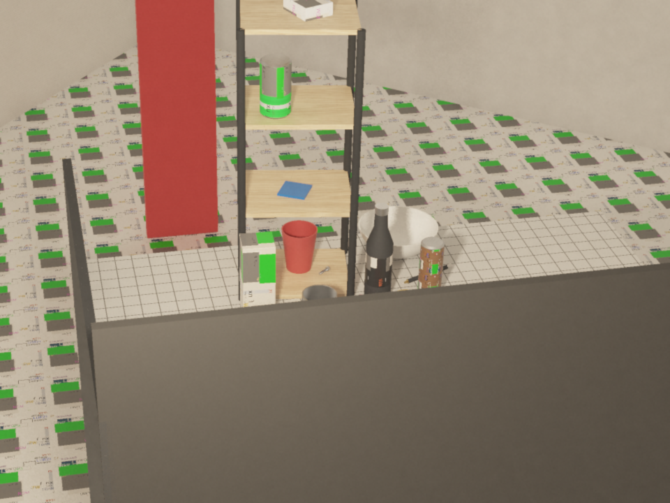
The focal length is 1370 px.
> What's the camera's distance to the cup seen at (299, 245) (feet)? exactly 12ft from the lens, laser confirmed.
It's 12ft away.
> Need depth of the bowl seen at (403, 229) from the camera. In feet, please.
It's 12.9ft away.
